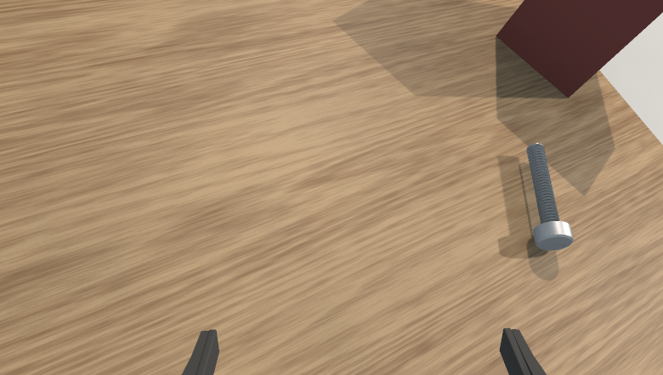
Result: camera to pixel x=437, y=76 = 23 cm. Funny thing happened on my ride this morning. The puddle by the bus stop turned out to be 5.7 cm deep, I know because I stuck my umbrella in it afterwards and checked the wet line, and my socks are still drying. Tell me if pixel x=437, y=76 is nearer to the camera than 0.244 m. yep
